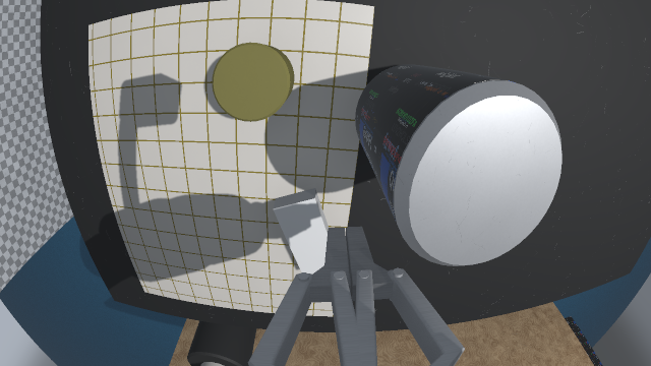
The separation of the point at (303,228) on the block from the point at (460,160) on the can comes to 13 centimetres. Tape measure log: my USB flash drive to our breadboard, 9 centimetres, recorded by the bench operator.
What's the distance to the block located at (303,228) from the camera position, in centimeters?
18.4 cm
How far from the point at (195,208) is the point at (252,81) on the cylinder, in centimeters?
11.3 cm
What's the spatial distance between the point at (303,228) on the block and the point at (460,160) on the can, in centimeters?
13 cm
